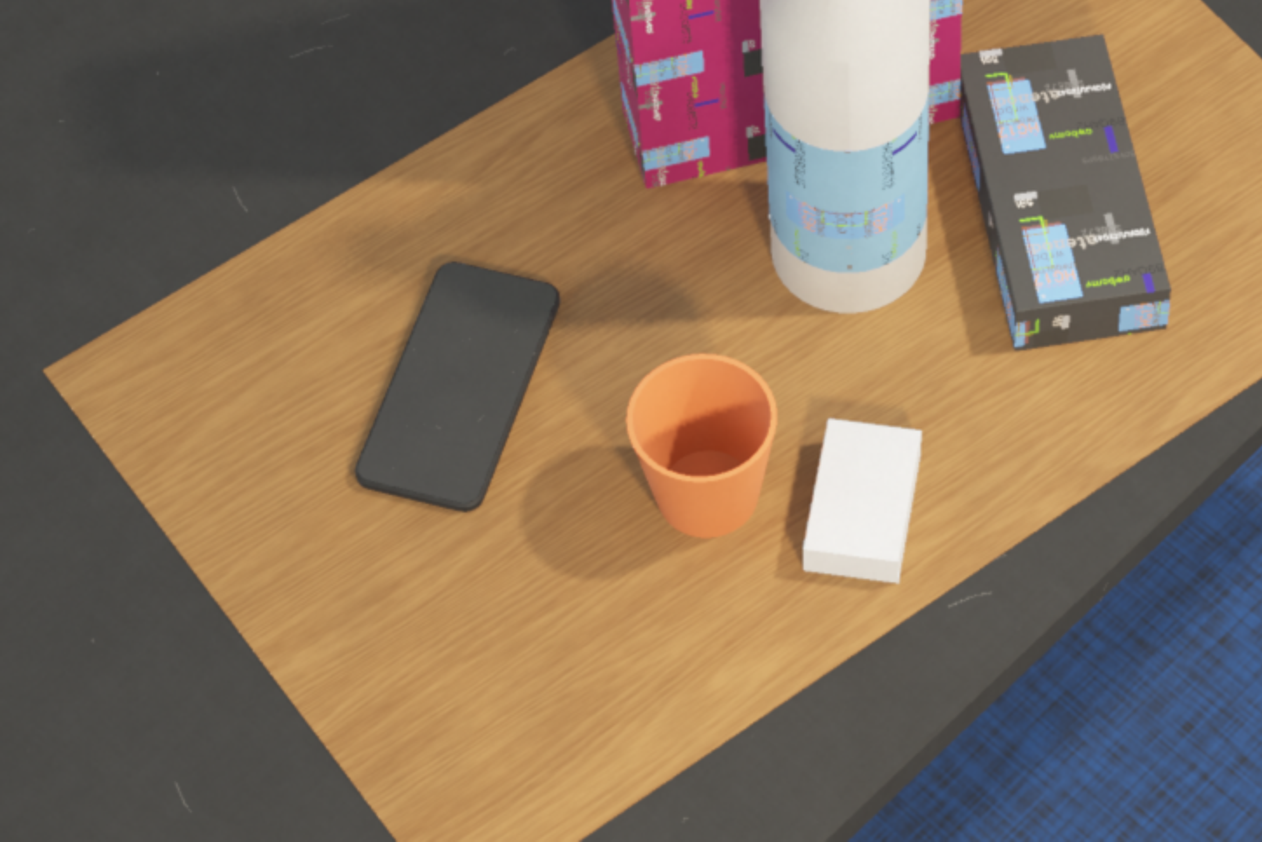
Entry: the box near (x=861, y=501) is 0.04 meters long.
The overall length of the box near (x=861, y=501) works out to 0.04 meters.
